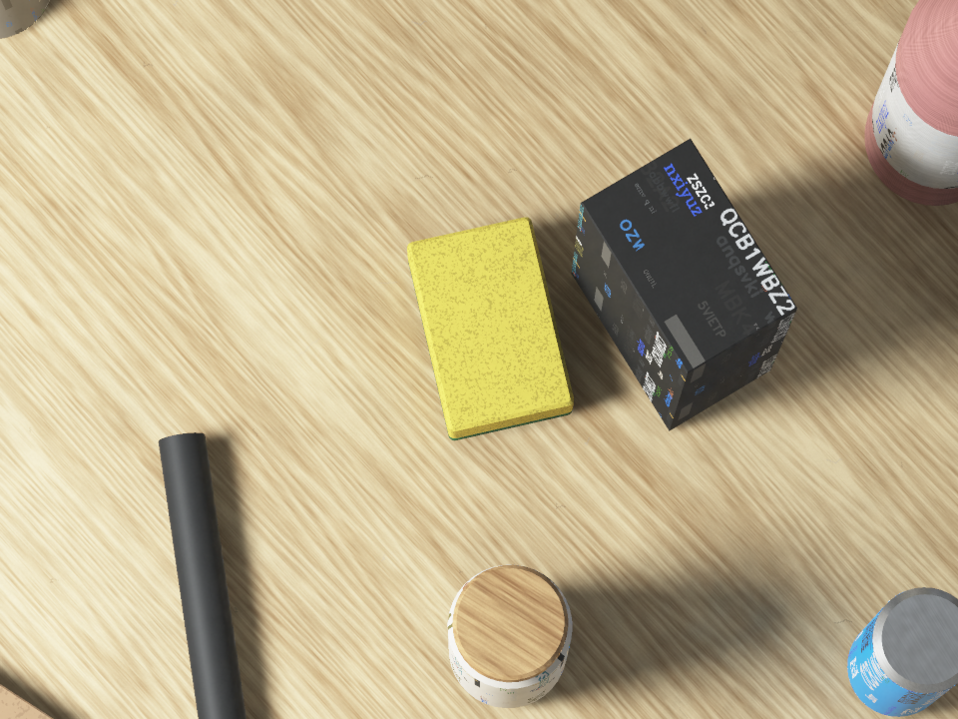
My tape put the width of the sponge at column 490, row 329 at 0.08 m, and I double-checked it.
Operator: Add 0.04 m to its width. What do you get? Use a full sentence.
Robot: That comes to 0.12 m.
